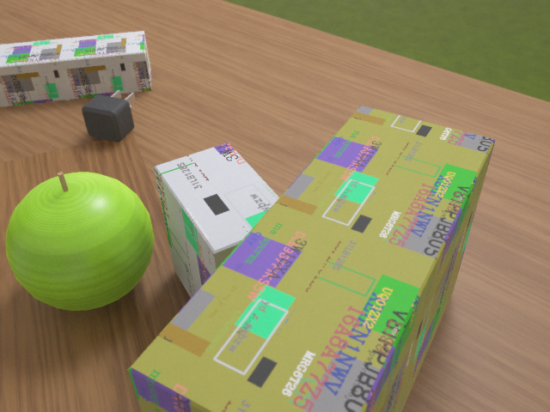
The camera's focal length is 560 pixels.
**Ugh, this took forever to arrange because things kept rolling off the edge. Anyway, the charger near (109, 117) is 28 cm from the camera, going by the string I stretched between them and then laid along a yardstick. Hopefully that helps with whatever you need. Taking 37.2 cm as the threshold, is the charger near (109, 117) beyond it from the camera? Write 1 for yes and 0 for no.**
0

